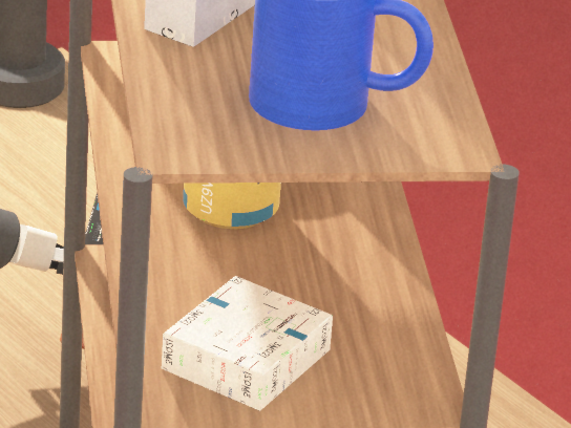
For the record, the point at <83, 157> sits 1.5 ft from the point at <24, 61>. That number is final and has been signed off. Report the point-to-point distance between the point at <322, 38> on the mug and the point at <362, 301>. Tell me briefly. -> It comes to 0.7 ft.
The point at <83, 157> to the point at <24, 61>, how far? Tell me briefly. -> According to the information above, 1.5 ft.
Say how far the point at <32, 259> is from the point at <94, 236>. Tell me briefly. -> 0.2 ft
